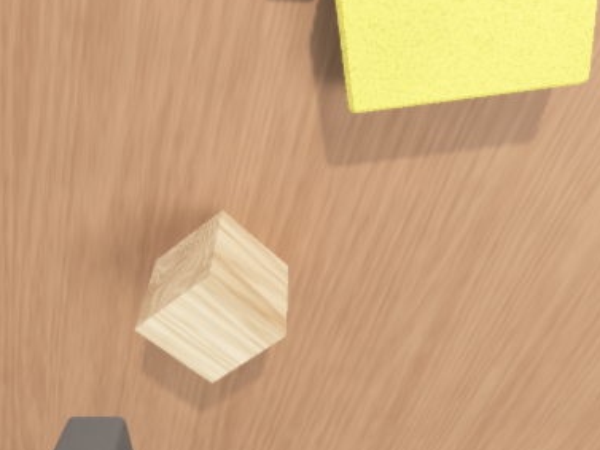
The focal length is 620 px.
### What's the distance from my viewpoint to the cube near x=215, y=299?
around 0.266 m

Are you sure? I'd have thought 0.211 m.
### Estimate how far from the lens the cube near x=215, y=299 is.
around 0.266 m

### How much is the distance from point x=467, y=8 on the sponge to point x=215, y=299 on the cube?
around 0.154 m

